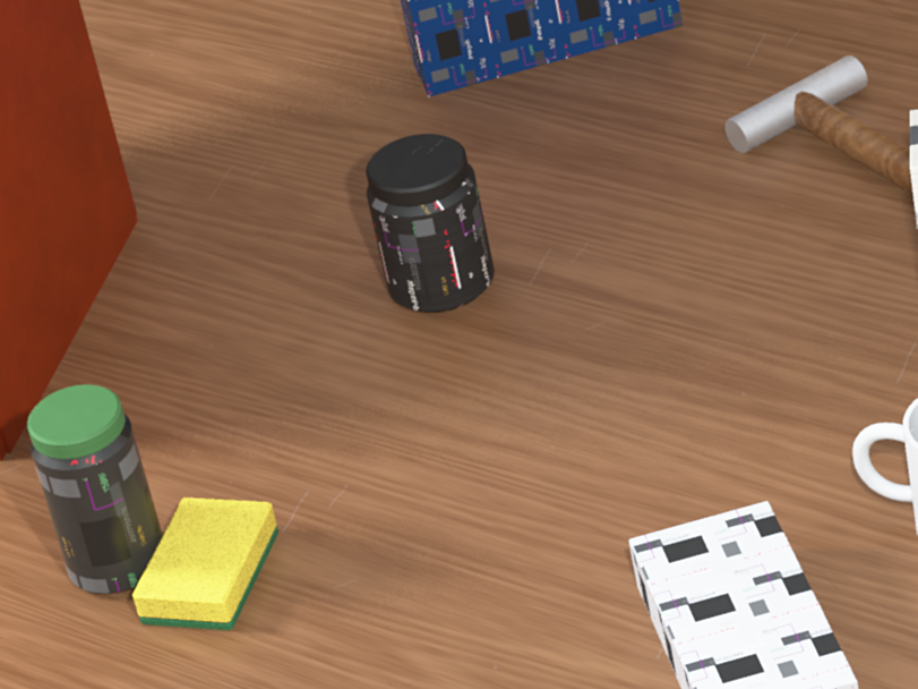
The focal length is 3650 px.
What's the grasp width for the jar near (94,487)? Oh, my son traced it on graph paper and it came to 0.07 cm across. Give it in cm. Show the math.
0.07 cm can't be right, so I'll go by the picture.
Distance from the camera: about 235.3 cm
Edges: (46, 504), (145, 474)
Size in pixels = sqrt((145 - 46)^2 + (504 - 474)^2) = 103 px
Physical size = distance from the camera * size in pixels / focal length = 235.3 * 103 / 3650 = 6.6 cm
